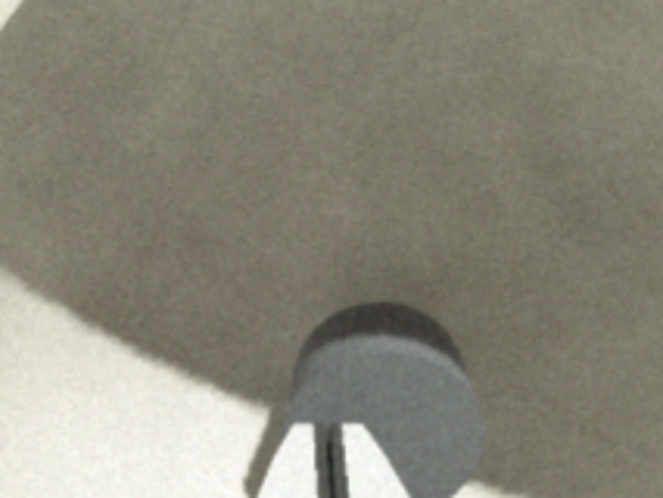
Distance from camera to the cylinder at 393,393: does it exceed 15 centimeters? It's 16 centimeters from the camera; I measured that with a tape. Yes
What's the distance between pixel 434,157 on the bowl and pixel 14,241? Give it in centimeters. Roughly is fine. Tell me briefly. It comes to 12 centimeters.
